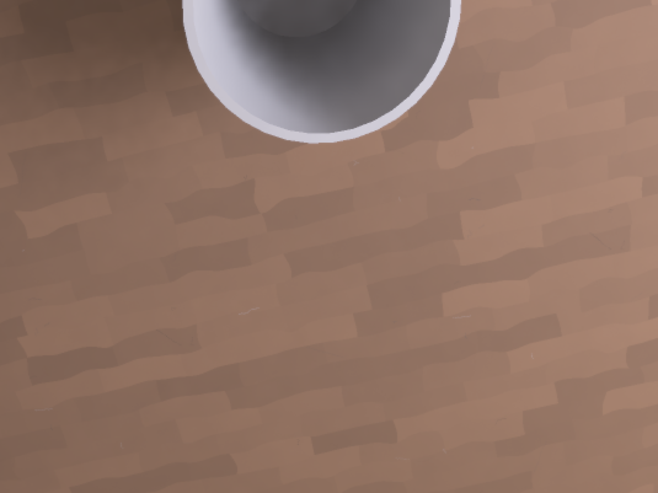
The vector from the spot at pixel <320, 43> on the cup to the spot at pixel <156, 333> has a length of 6 inches.
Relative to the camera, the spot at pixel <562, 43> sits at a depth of 16 inches.
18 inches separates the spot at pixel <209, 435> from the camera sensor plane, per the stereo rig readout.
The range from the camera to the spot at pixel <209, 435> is 18 inches.
